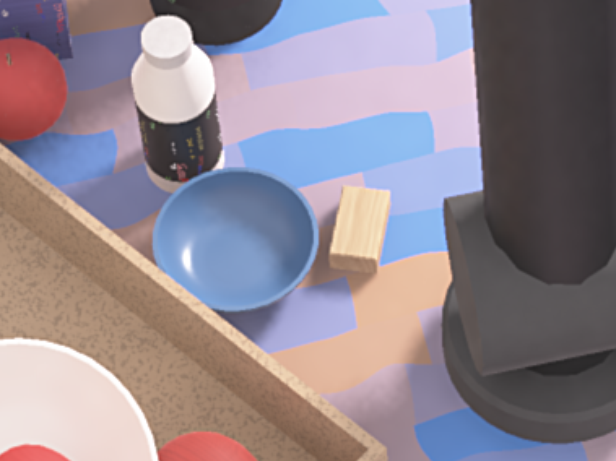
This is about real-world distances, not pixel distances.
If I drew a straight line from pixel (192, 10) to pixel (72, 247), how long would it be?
Somewhere around 0.2 m.

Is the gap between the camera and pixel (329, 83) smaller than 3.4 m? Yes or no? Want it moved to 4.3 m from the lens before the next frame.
yes

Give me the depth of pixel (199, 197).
About 2.4 m from the camera.

